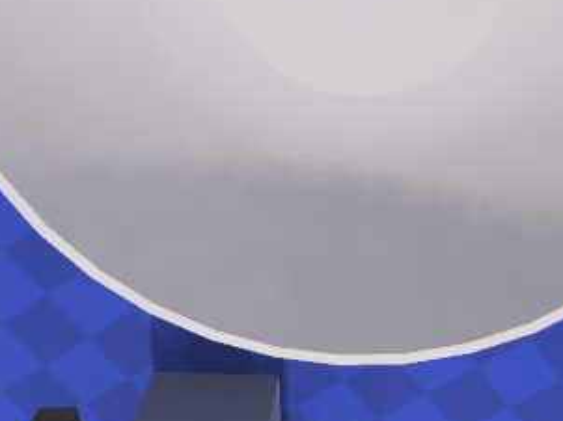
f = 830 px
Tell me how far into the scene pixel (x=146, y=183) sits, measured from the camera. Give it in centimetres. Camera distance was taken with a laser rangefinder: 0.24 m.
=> 24
